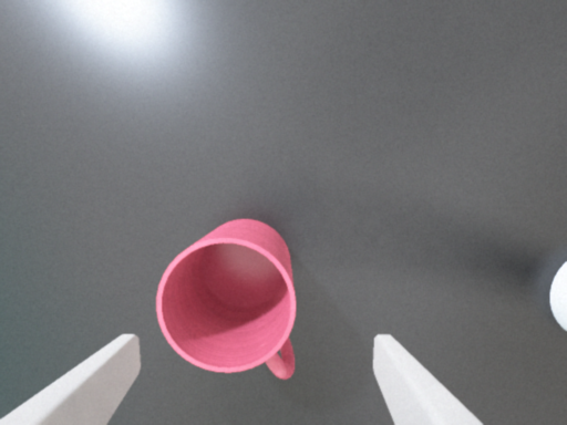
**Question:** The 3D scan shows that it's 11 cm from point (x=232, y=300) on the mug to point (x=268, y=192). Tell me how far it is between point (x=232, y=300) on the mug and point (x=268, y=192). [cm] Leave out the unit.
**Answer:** 11

